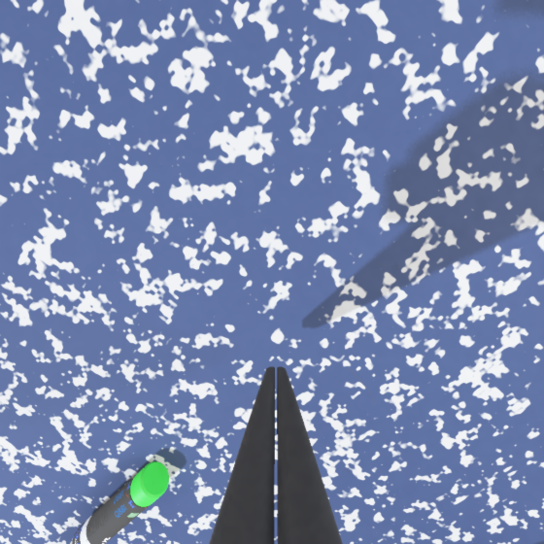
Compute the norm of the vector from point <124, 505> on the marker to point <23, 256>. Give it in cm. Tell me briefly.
Roughly 15 centimeters.
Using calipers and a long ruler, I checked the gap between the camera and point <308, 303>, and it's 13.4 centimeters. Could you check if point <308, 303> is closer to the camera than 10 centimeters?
nope
